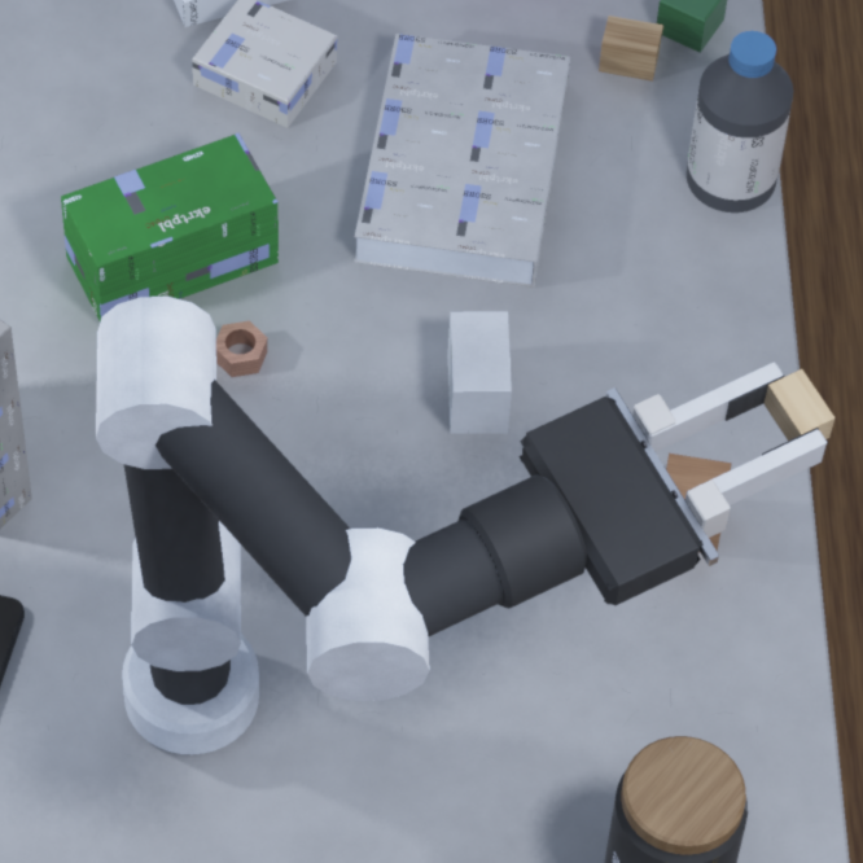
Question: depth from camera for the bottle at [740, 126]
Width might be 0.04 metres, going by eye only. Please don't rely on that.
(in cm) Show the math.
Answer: Real size ≈ 6.2 cm
Endpoints: (694, 114), (785, 129)
Size in the image = √((785 - 694)² + (129 - 114)²) = 92 px
Focal length ≈ 3380 px
Distance from the camera = focal length · real size / size in the image = 3380 · 6.2 / 92 = 227.8 cm
